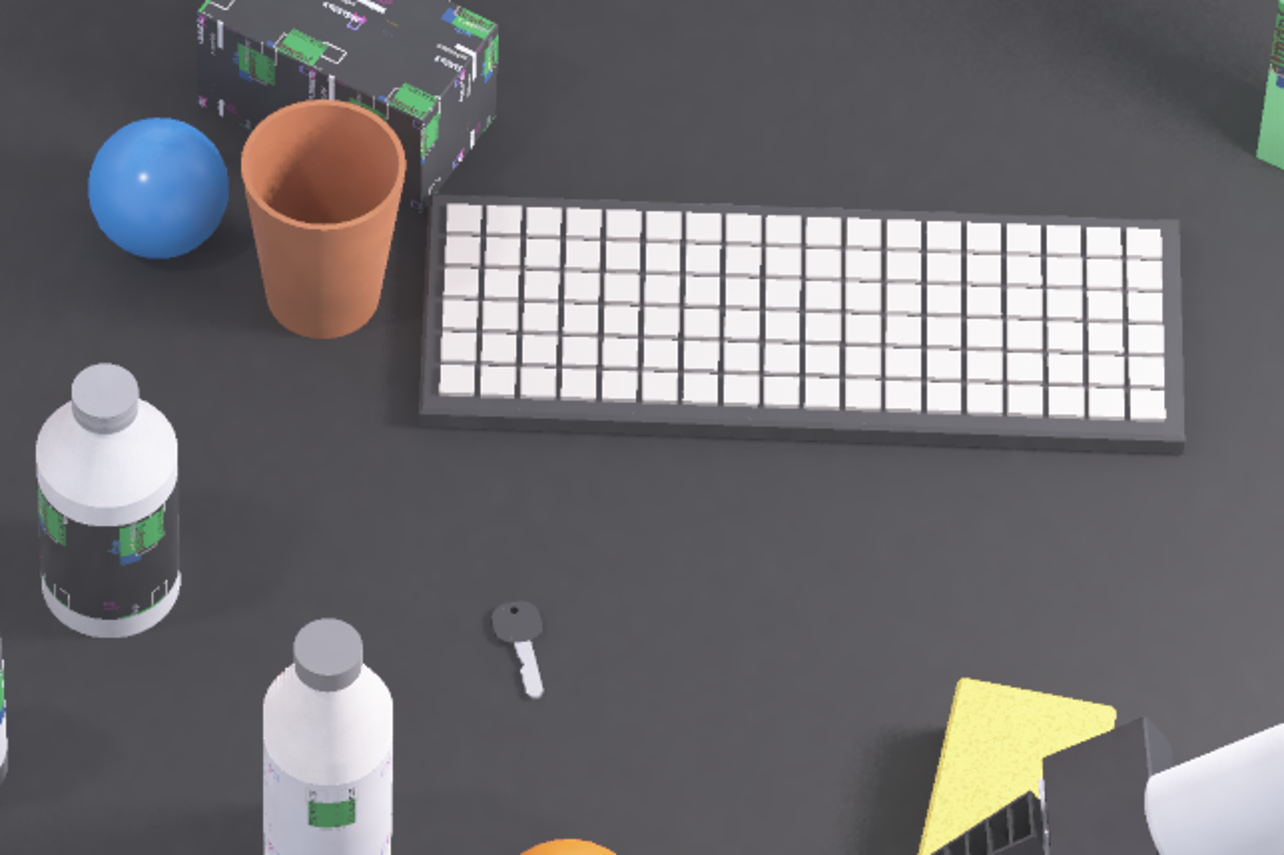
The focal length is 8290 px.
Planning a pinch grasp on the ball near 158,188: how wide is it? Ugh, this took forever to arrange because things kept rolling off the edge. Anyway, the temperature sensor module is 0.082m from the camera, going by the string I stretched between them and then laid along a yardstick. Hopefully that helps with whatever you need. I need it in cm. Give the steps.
Depth ≈ 391.6 cm
Opposite edges: (109, 237), (206, 139)
Apparent size = √((206 − 109)² + (237 − 139)²) = 138 px
Real size = depth × apparent size / focal length = 391.6 × 138 / 8290 = 6.5 cm
